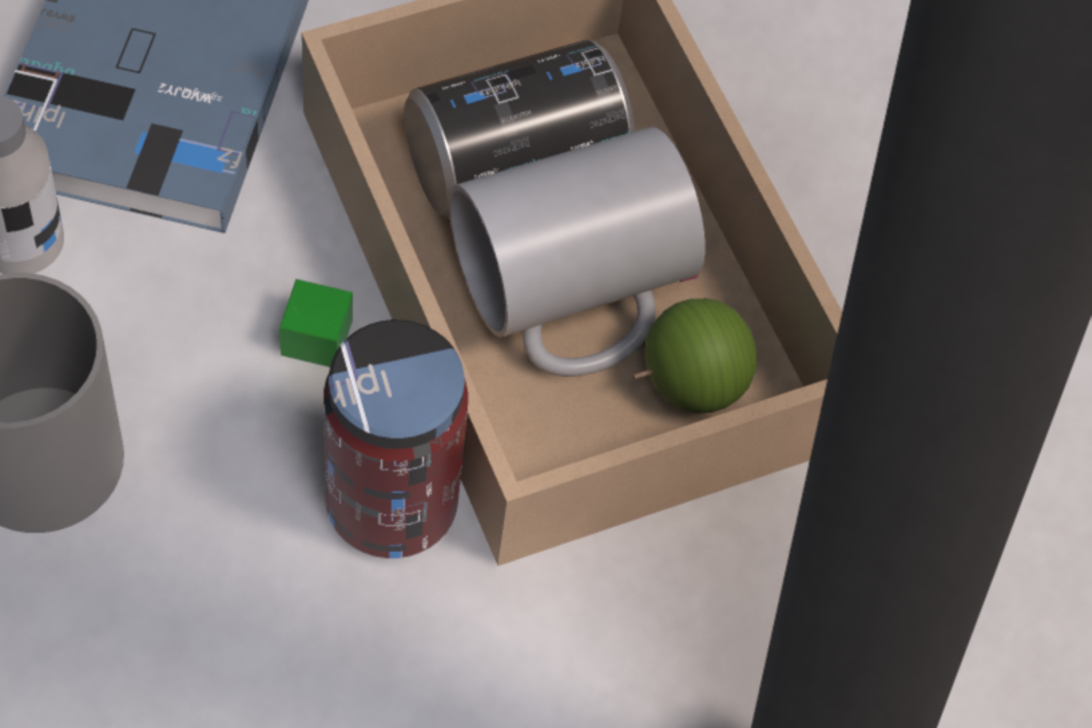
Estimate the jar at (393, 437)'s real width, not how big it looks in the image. 6.6 cm
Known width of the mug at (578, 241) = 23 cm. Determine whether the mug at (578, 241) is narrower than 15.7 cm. no
